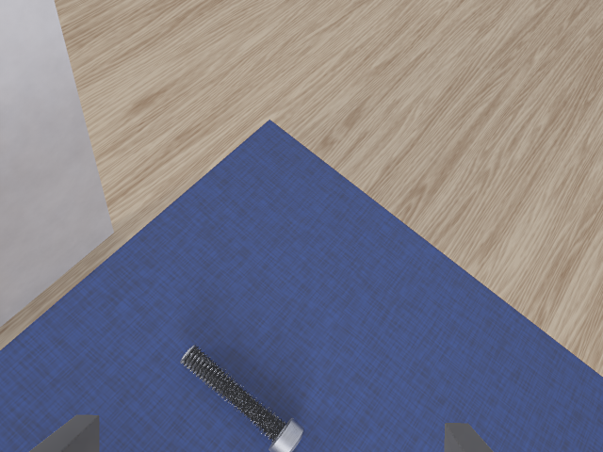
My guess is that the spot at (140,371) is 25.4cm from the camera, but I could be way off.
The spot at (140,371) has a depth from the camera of 33.6cm.
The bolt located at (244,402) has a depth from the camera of 32.5cm.
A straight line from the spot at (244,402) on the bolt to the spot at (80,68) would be 123.2cm long.
